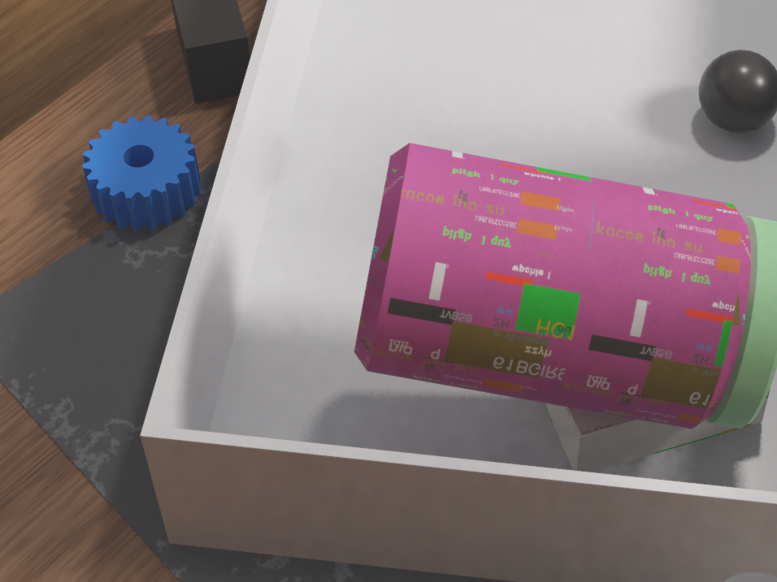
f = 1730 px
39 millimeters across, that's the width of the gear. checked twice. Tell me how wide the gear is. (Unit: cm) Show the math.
True span = 3.9 cm, as given
There's nothing to calculate: the width is 3.9 cm.
